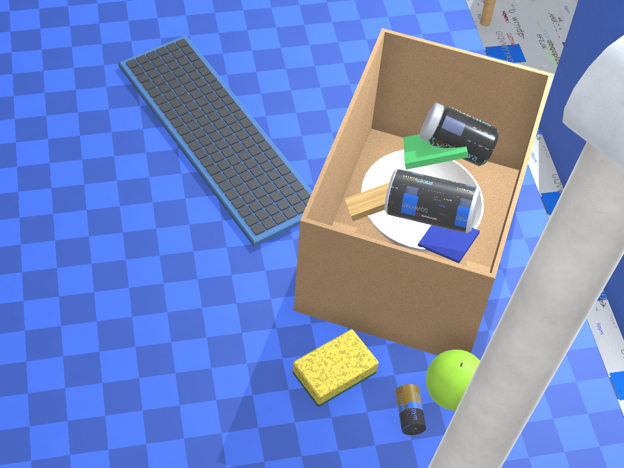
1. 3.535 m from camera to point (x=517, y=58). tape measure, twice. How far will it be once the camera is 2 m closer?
1.535 m.
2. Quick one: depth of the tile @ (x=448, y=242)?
2.002 m.
